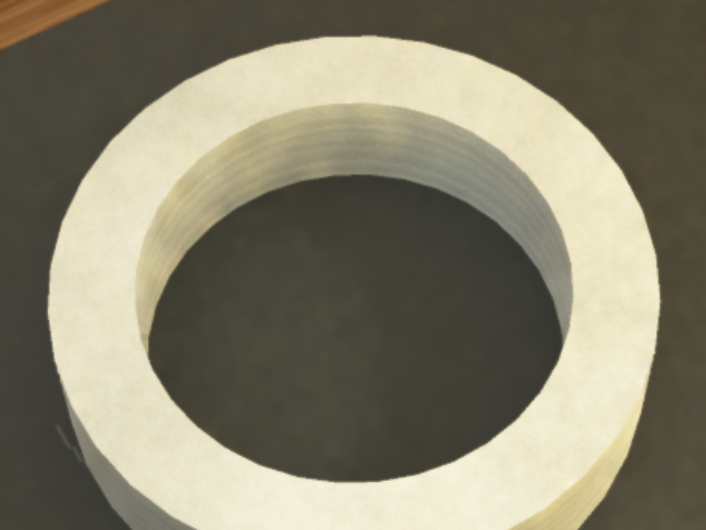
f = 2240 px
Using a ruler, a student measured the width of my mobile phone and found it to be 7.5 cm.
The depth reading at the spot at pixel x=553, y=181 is 40 cm.
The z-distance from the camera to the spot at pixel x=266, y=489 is 37 cm.
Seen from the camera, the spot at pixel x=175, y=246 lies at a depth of 41 cm.
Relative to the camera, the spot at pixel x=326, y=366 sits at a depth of 41 cm.
